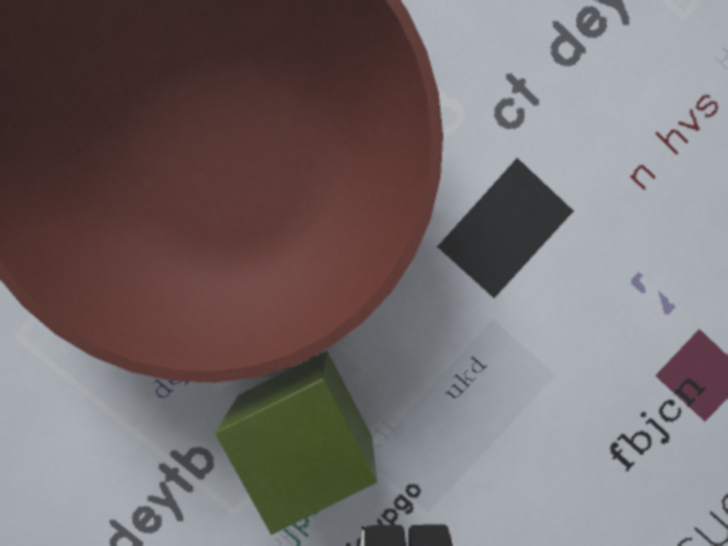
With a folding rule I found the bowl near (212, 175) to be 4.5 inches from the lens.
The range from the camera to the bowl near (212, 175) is 4.5 inches.
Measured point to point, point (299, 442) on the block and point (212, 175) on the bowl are 2.3 inches apart.
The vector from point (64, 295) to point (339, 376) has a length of 2.2 inches.
